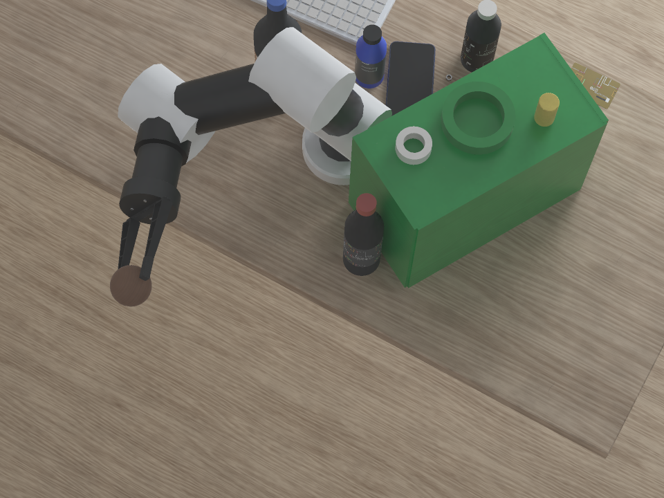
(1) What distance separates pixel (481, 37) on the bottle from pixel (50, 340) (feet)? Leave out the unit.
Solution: 3.9
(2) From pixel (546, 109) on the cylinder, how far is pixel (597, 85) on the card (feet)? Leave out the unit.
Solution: 1.3
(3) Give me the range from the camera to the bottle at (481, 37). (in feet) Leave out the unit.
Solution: 8.4
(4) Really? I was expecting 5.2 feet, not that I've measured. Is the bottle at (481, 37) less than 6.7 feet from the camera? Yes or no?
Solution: No
